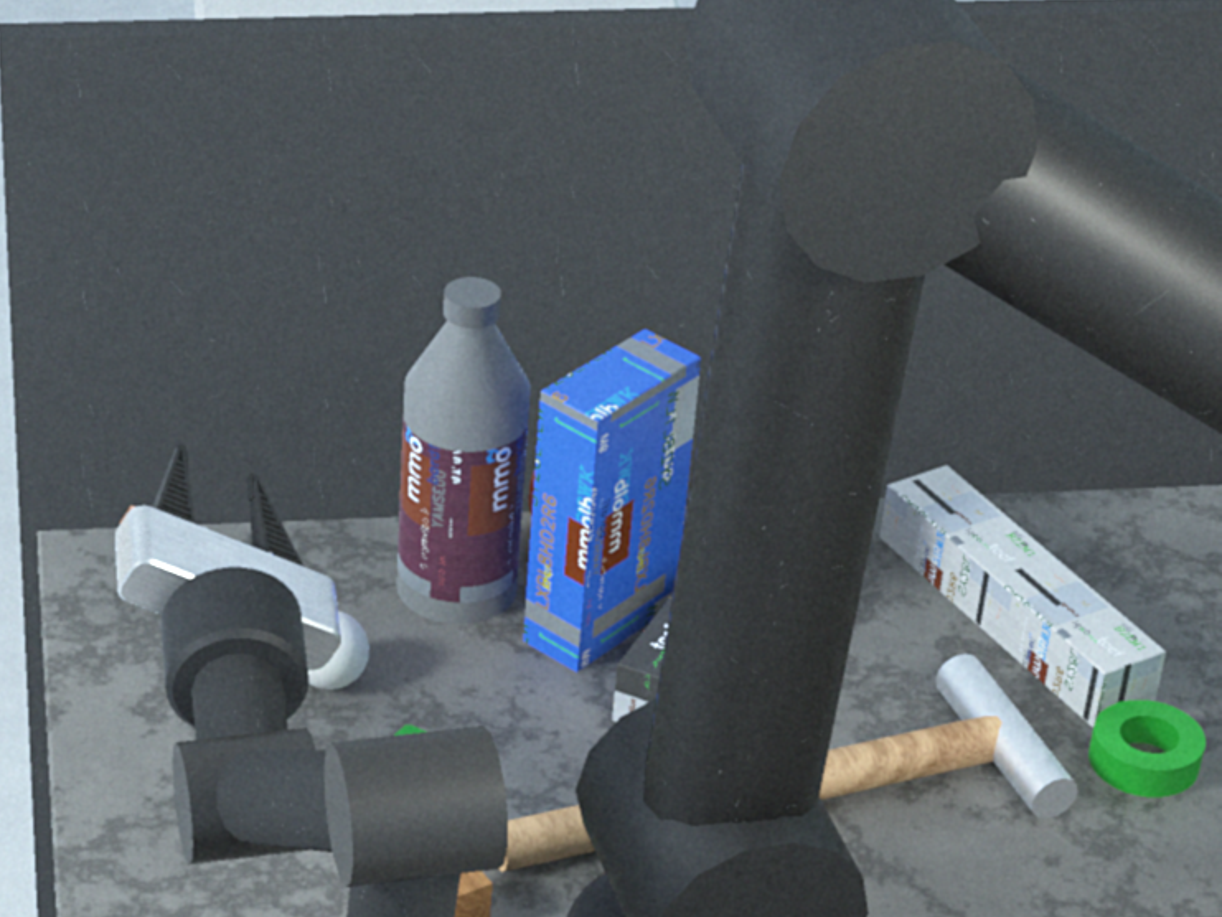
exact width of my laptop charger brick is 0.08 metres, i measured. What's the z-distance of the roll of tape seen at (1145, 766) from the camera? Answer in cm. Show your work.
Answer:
True size ≈ 5.8 cm
Edge pixels: (1092, 734), (1200, 762)
Apparent size = sqrt((1200 - 1092)^2 + (762 - 734)^2) = 112 px
Focal length ≈ 3490 px
Distance = focal length * true size / apparent size = 3490 * 5.8 / 112 = 180.7 cm
